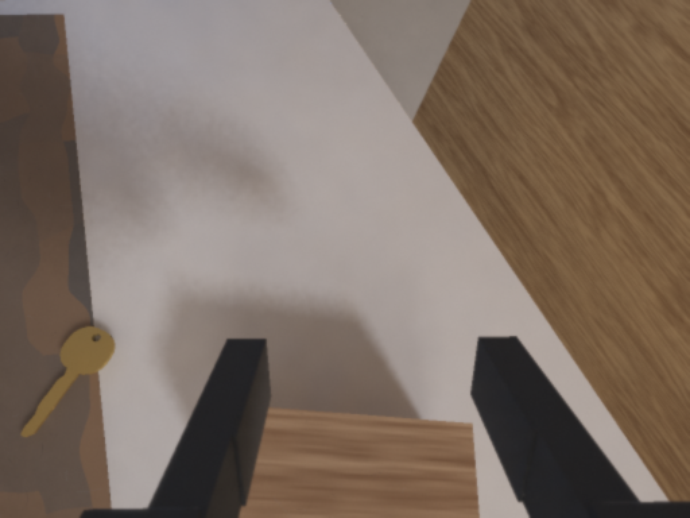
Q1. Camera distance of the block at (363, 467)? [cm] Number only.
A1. 16

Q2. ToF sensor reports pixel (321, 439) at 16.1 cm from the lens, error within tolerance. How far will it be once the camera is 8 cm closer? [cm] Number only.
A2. 8.1

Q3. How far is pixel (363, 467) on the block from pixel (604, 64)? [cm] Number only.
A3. 45.3

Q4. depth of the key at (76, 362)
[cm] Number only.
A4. 19.7

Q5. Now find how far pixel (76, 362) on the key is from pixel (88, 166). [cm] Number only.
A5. 11.9

